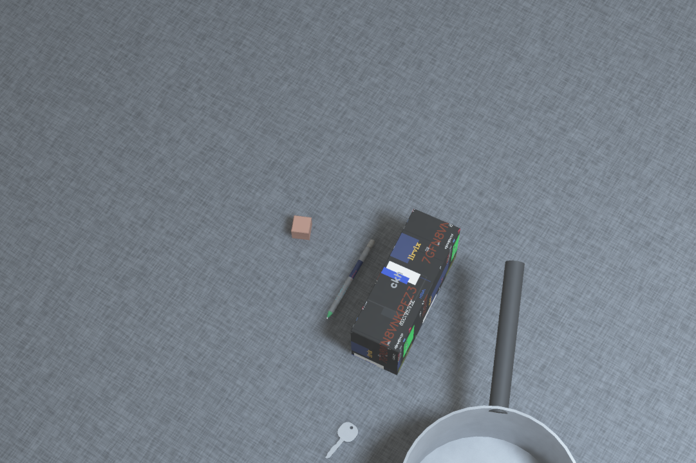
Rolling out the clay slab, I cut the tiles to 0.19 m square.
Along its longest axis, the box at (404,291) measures 0.19 m.
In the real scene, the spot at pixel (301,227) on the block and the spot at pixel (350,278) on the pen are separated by 0.09 m, point to point.
